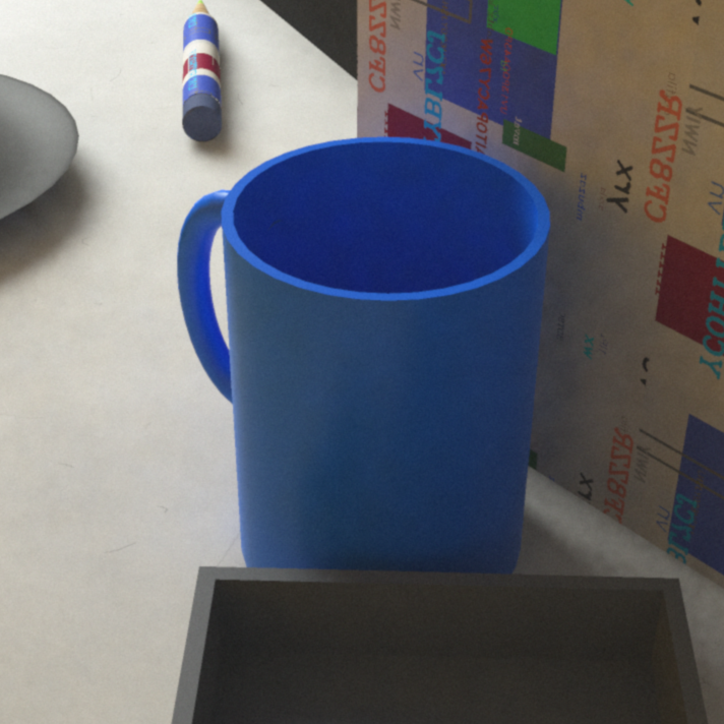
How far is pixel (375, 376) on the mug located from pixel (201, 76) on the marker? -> The segment joining pixel (375, 376) on the mug and pixel (201, 76) on the marker has a length of 34.4 cm.
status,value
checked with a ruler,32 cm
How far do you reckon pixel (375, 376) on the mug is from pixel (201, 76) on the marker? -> The distance from pixel (375, 376) on the mug to pixel (201, 76) on the marker is 32 cm.
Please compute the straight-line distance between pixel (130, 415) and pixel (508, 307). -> Measured point to point, pixel (130, 415) and pixel (508, 307) are 16.2 cm apart.
